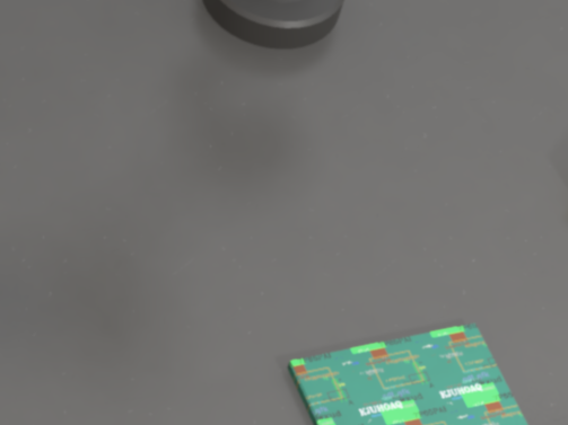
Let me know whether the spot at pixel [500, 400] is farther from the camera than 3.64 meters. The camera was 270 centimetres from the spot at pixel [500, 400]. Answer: no
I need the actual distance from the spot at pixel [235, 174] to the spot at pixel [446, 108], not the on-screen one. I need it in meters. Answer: I get 0.29 meters.
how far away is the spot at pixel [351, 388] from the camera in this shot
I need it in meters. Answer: Depth: 2.67 meters.
